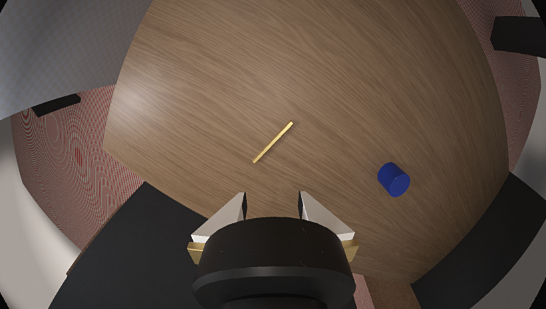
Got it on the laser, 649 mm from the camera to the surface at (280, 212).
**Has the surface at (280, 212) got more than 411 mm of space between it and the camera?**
yep

